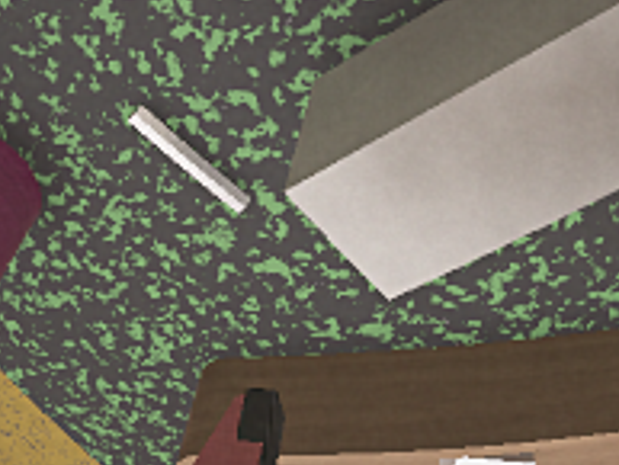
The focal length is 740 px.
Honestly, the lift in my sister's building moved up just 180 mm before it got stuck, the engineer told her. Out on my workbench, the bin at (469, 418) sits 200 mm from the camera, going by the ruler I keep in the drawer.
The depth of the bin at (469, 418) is 200 mm.
